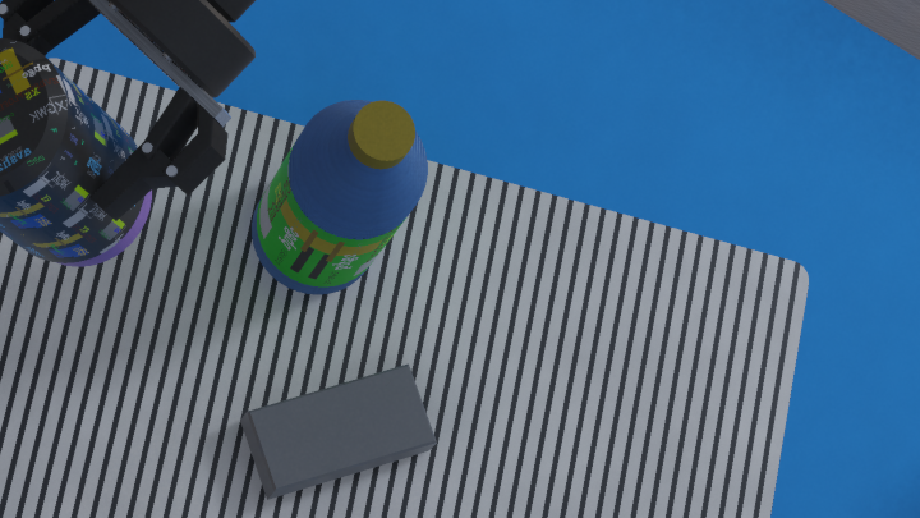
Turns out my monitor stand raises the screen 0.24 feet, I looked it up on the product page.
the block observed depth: 5.5 feet
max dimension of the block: 0.3 feet
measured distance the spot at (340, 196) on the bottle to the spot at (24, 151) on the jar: 1 foot
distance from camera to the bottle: 5.3 feet
